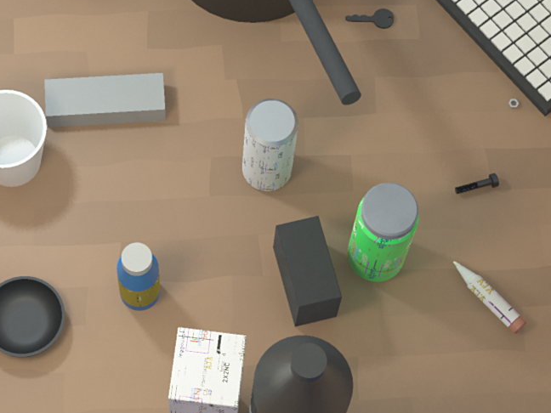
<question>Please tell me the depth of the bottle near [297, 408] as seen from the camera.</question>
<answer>145 cm.</answer>
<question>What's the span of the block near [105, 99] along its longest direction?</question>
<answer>13 cm.</answer>
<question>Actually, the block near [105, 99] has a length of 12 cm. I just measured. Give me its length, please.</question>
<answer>12 cm.</answer>
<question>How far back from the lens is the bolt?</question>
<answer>170 cm.</answer>
